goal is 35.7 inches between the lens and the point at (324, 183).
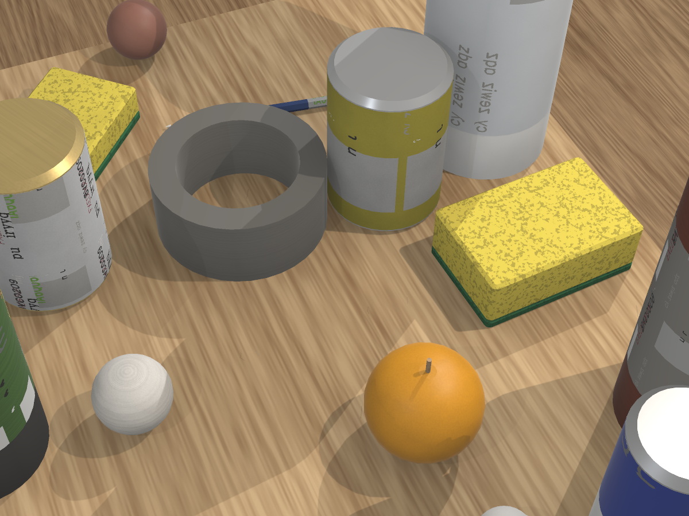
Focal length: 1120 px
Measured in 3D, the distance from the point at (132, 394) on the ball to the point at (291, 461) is 3.7 inches.
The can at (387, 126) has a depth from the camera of 25.2 inches.
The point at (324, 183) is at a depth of 26.8 inches.
